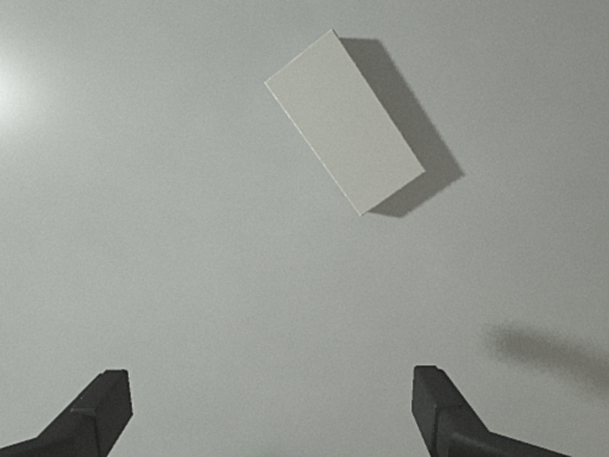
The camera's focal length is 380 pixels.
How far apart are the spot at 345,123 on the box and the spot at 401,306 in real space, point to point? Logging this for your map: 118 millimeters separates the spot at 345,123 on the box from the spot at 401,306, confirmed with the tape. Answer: 118 millimeters
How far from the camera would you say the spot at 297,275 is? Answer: 234 millimeters.
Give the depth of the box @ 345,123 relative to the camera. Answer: 193 millimeters from the camera.
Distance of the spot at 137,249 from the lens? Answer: 230 millimeters from the camera.
